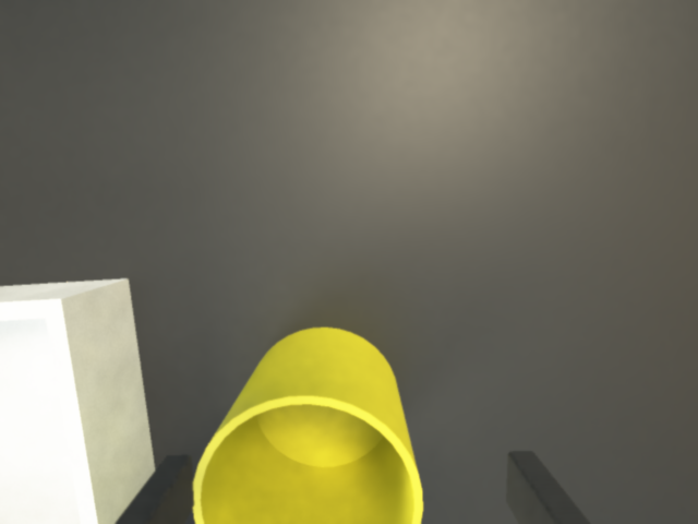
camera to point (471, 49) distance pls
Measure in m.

0.2 meters

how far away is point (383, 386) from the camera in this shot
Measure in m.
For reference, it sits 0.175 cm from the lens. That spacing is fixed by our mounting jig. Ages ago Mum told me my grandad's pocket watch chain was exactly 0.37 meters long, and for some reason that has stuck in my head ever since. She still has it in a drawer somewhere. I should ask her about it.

It looks closer to 0.175 meters, so I'd double-check that 0.175 cm.

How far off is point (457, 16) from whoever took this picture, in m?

0.198 meters

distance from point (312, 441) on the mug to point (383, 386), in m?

0.079 meters

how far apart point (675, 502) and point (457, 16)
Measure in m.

0.305 meters

